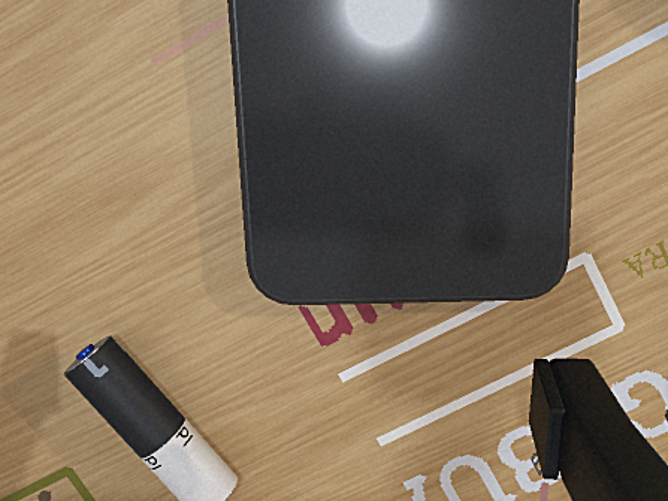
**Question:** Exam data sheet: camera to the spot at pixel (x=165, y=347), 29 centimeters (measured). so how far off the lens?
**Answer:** 29 centimeters

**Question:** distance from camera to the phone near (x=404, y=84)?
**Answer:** 24.8 centimeters

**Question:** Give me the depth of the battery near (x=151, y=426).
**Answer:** 27.8 centimeters

